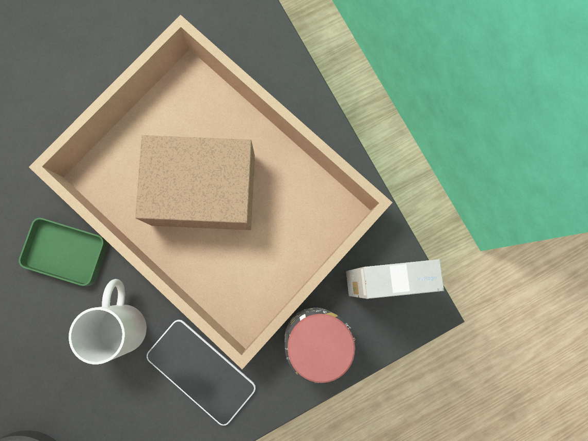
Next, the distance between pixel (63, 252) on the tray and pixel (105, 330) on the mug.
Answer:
The 3D distance between pixel (63, 252) on the tray and pixel (105, 330) on the mug comes to 13.3 centimetres.
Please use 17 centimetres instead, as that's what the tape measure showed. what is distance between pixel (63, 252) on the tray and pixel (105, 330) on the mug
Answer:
Pixel (63, 252) on the tray and pixel (105, 330) on the mug are 17 centimetres apart.
